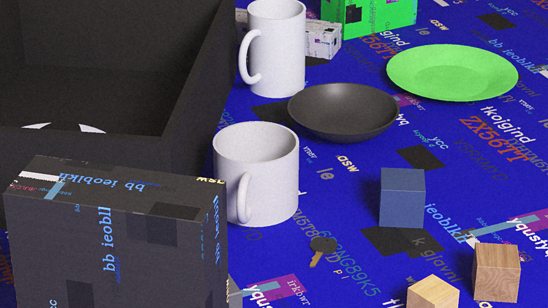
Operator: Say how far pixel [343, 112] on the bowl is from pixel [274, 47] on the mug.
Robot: 4.7 inches
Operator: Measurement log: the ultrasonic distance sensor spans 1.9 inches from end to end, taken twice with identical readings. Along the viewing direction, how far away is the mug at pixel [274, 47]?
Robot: 56.3 inches
